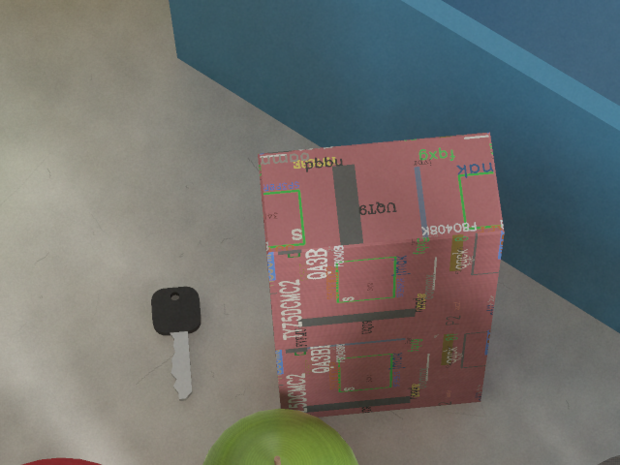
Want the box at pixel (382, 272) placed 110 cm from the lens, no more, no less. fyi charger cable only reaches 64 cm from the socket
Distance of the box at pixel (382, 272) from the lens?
84.5 cm
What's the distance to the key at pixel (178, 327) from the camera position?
99.5 cm
